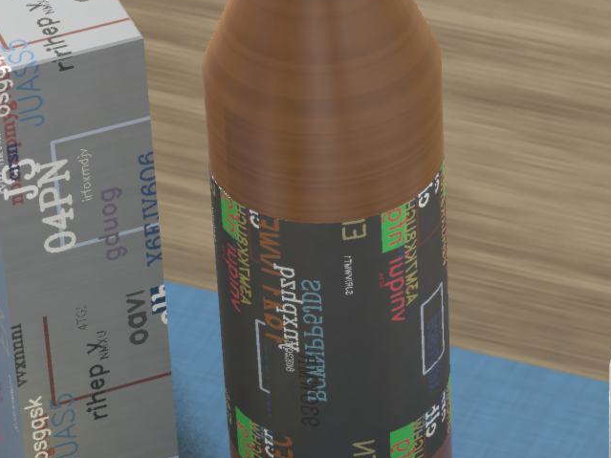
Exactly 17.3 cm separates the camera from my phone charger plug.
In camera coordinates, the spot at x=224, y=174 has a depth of 118.3 cm.
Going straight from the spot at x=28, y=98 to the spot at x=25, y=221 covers 4.6 cm.
